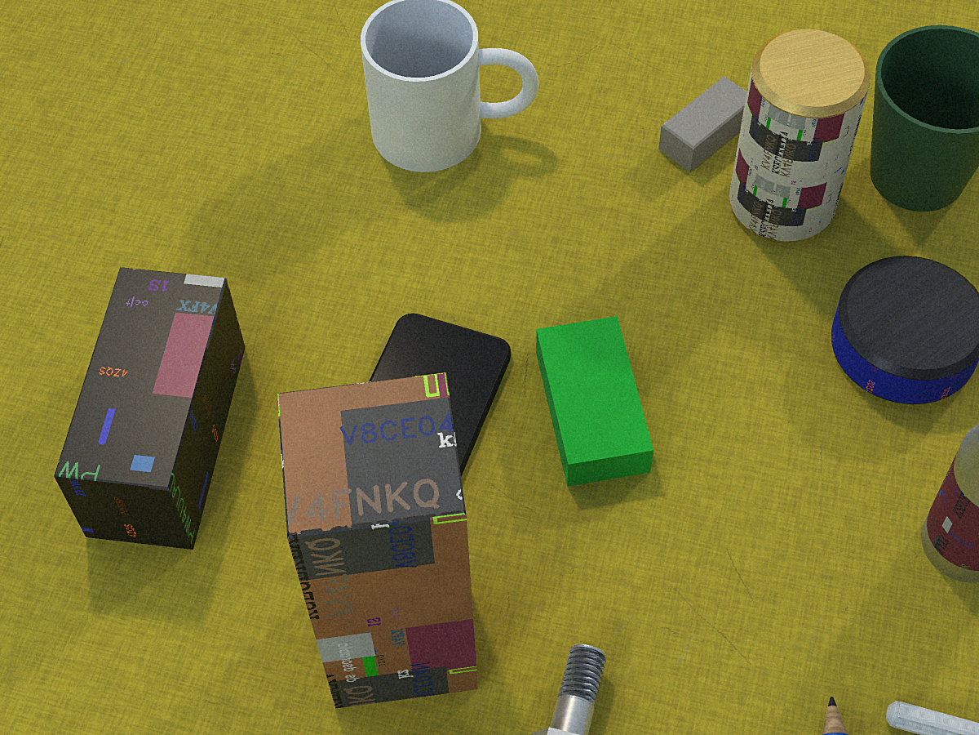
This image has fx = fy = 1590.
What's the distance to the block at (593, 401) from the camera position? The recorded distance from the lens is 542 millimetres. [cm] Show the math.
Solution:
Depth = 54.2 cm (from the question)
Answer: 54.2 cm
